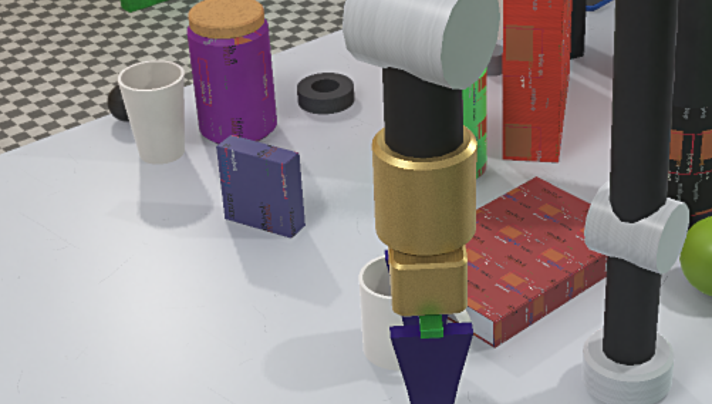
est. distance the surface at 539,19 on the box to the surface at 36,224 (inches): 21
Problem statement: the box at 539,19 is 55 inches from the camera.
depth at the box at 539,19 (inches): 55
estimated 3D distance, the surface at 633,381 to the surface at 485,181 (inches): 15
